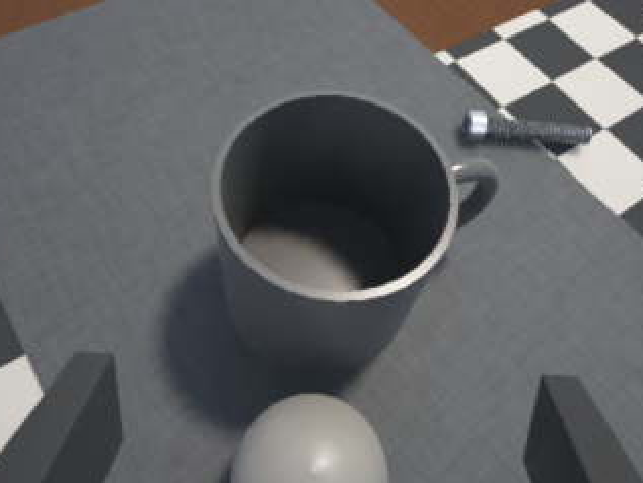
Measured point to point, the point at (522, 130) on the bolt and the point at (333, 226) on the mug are 131 mm apart.
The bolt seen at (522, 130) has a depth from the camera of 327 mm.
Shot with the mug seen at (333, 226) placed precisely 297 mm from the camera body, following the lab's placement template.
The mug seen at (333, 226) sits 297 mm from the camera.
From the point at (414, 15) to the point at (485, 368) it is 1486 mm.
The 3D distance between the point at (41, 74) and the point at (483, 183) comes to 269 mm.
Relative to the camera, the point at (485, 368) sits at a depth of 275 mm.
